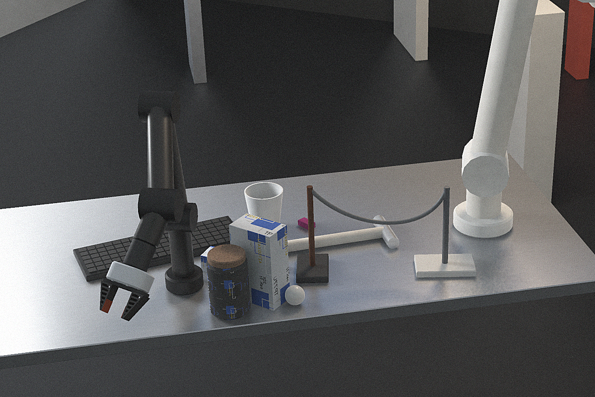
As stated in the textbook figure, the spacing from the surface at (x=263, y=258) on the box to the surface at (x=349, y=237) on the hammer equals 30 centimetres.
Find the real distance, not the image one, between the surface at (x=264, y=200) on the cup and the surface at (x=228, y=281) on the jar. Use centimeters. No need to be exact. 32
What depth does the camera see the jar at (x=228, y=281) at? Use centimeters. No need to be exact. 203
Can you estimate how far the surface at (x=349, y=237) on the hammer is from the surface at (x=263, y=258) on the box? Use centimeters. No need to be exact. 30
